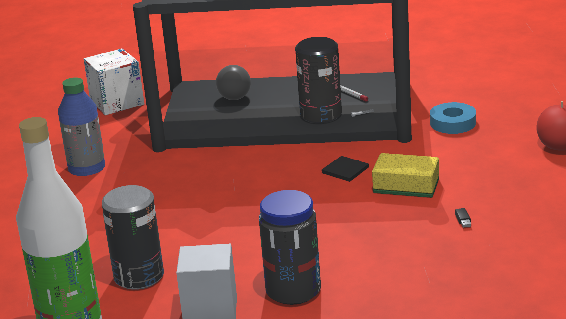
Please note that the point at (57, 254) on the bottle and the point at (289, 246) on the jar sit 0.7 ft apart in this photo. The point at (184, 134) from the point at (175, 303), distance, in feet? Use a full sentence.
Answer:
A straight line from the point at (184, 134) to the point at (175, 303) would be 1.1 ft long.
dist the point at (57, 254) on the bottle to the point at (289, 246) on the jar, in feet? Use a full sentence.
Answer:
The segment joining the point at (57, 254) on the bottle and the point at (289, 246) on the jar has a length of 0.7 ft.
